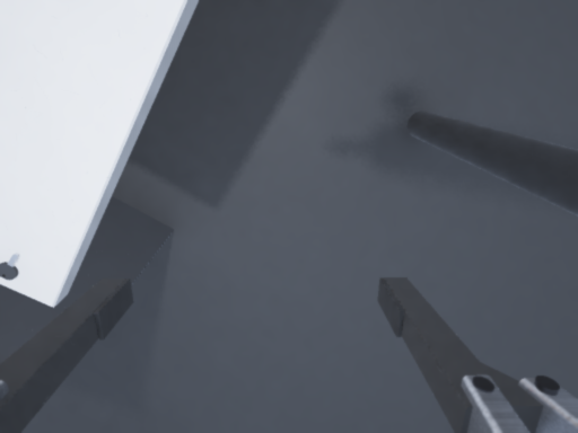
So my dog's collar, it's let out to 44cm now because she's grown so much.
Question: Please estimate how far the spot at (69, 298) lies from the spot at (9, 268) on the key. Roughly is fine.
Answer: 51cm

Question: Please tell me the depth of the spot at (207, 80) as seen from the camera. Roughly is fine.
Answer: 108cm

